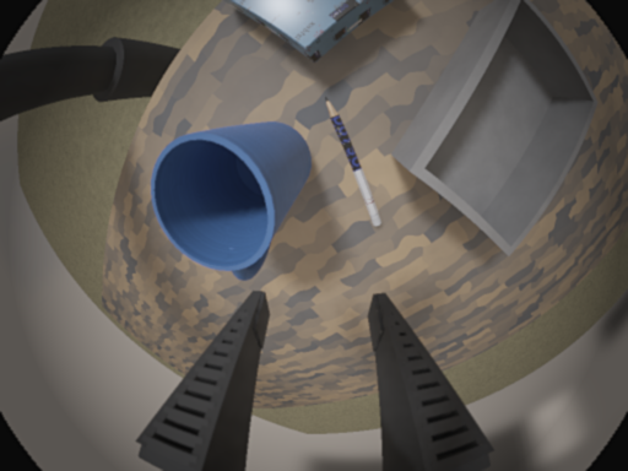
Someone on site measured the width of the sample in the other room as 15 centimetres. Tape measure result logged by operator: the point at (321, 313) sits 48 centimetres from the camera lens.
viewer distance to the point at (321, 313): 48 centimetres
